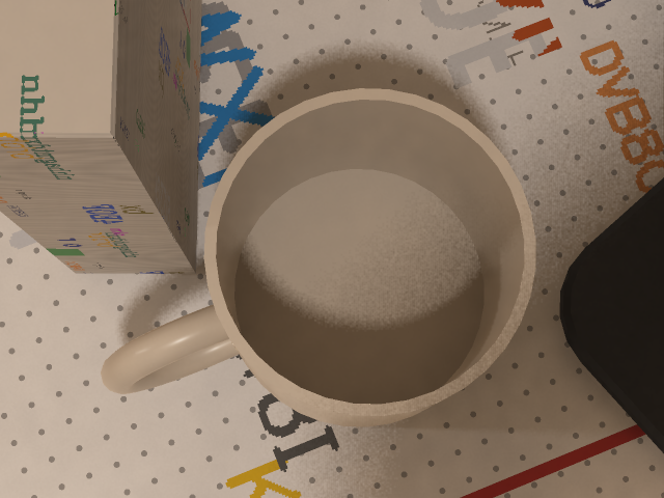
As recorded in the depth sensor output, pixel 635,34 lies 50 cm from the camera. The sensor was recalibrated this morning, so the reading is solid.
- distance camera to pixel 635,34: 50 cm
